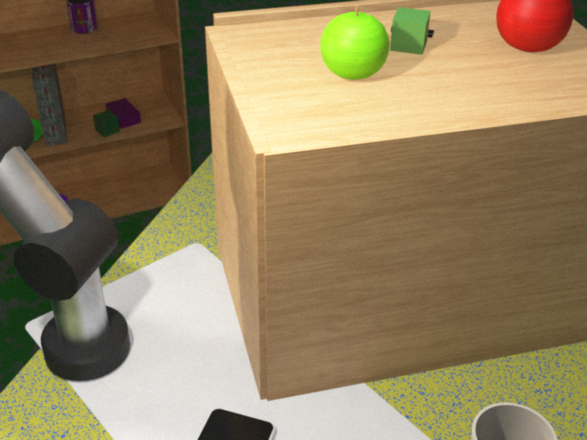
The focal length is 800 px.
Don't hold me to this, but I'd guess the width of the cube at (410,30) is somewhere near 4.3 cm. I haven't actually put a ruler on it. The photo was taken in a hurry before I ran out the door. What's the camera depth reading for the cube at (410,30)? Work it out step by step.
Actual size ≈ 3.8 cm
Endpoints: (392, 28), (428, 33)
Apparent size = √((428 - 392)² + (33 - 28)²) = 36 px
Distance = focal length × actual size / apparent size = 800 × 3.8 / 36 = 84.4 cm
